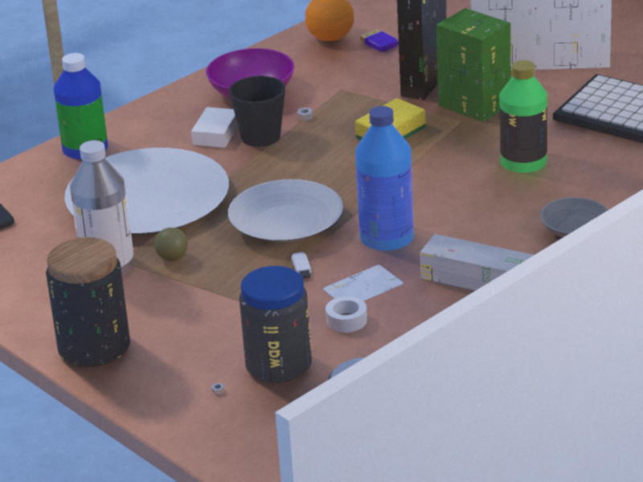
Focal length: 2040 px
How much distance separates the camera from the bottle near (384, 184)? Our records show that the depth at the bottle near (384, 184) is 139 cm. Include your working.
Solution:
Distance = 139.0 cm, as given
There's nothing to calculate: the depth is 139.0 cm.
